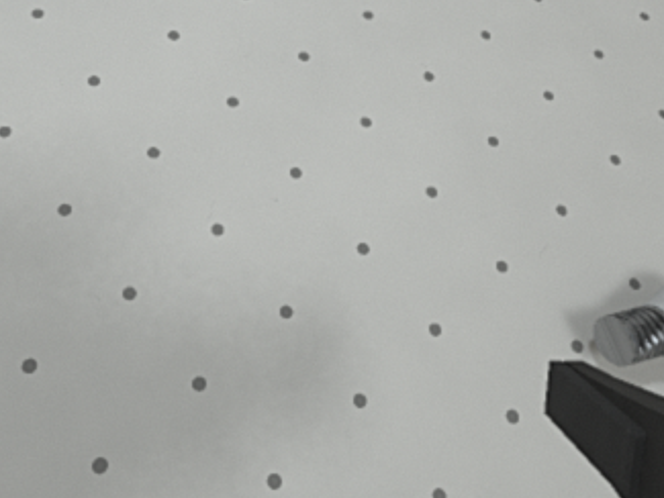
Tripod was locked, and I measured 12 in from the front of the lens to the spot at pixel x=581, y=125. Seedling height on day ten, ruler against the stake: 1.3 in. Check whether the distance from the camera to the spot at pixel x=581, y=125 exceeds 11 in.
yes
